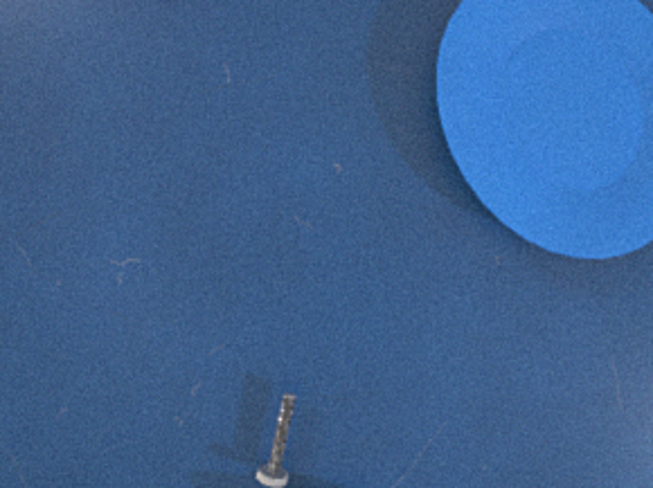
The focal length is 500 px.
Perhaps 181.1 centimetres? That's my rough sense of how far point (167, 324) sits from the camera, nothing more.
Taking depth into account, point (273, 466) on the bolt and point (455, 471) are 8.9 centimetres apart.
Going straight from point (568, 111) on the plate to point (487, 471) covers 18 centimetres.
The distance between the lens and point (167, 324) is 22.3 centimetres.
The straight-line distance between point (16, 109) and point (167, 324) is 13.9 centimetres.
